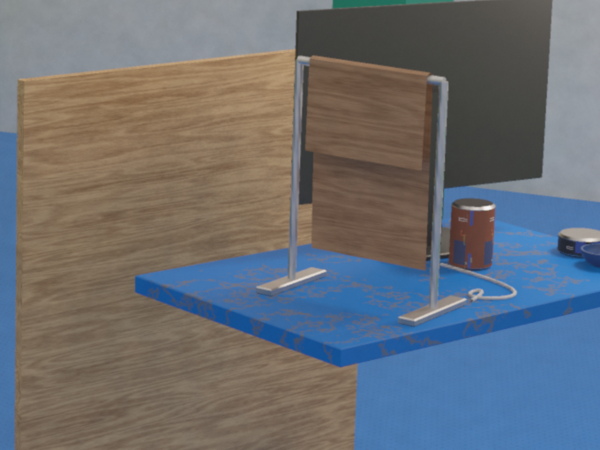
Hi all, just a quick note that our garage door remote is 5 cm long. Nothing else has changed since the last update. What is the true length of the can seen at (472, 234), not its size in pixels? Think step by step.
Distance from the camera ≈ 394.1 cm
Endpoints: (470, 270), (473, 199)
Span in pixels = √((473 − 470)² + (270 − 199)²) = 71 px
Focal length ≈ 2350 px
Real span = distance from the camera × span in pixels ÷ focal length = 394.1 × 71 ÷ 2350 = 11.9 cm
